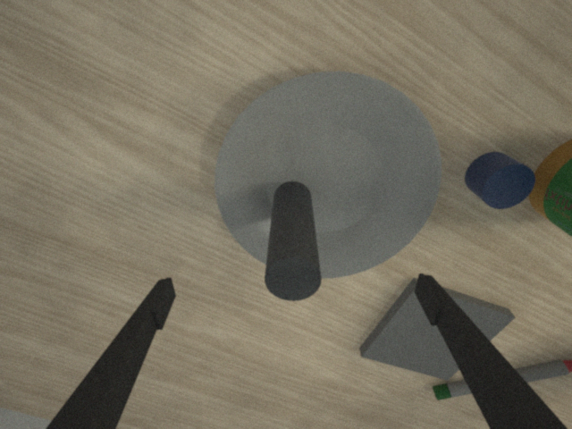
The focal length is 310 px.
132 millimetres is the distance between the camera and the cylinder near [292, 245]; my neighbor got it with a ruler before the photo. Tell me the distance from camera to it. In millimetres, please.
132 millimetres.
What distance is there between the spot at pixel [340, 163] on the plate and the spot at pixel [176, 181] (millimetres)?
103 millimetres.
